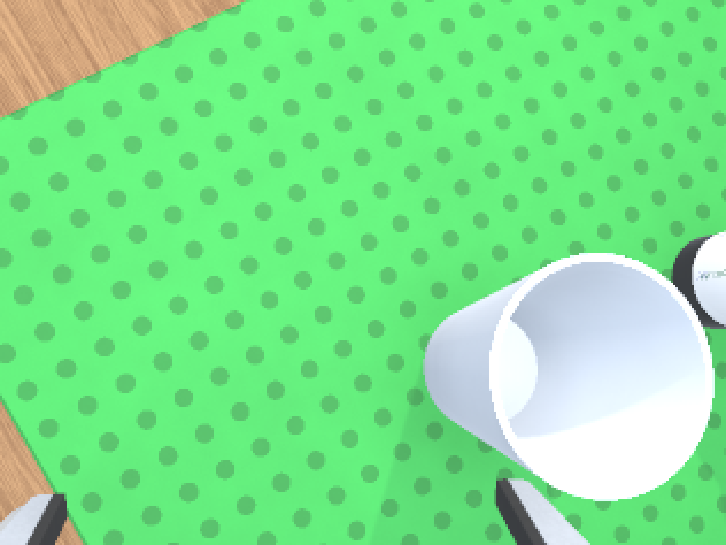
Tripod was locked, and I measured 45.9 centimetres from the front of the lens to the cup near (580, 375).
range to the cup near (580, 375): 45.9 centimetres
